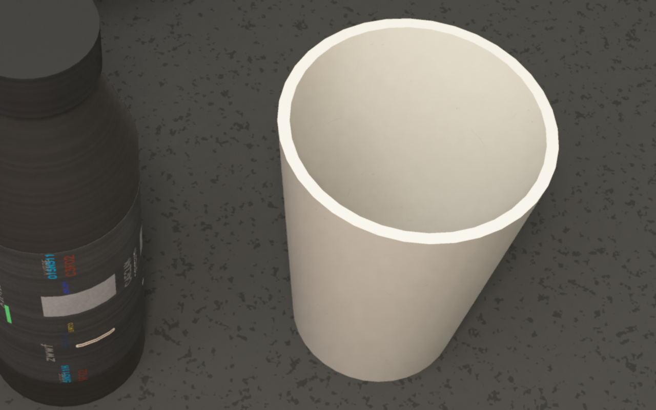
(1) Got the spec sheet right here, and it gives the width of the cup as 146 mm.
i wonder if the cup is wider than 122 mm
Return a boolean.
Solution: true
